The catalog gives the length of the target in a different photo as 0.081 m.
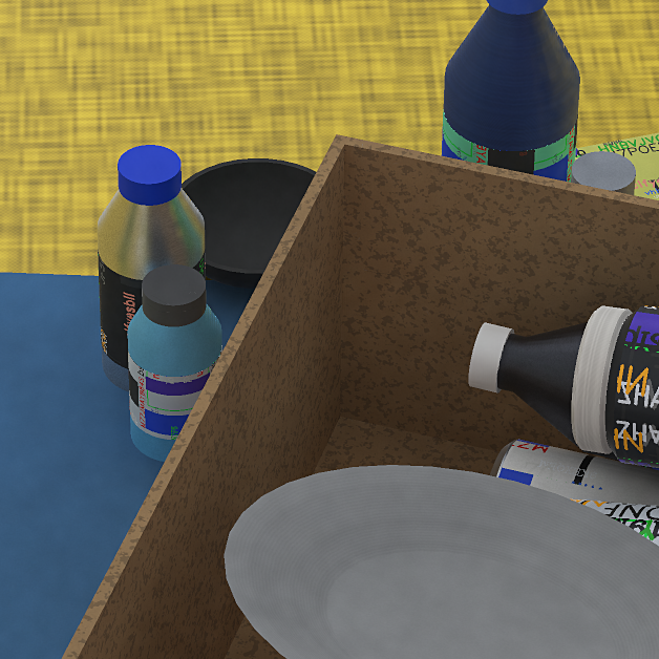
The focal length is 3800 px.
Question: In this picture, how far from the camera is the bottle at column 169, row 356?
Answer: The depth is 1.78 m.

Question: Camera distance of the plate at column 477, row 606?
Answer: Depth: 1.56 m.

